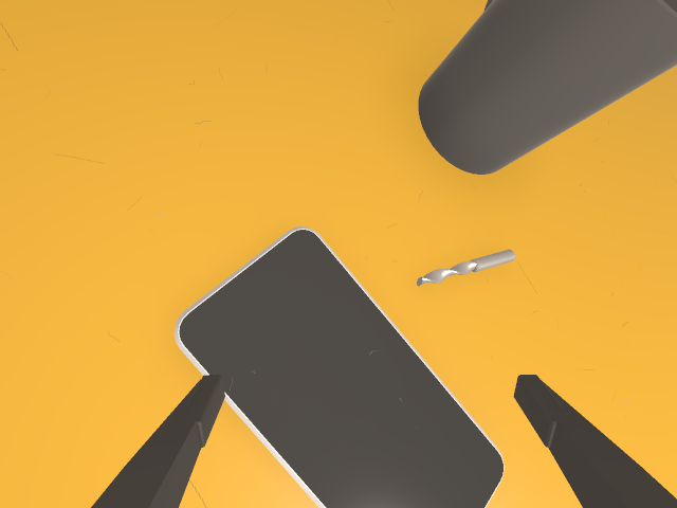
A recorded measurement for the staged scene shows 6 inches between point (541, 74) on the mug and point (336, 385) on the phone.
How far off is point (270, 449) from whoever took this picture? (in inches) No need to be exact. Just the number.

5

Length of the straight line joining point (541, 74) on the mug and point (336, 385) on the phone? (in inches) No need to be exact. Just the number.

6

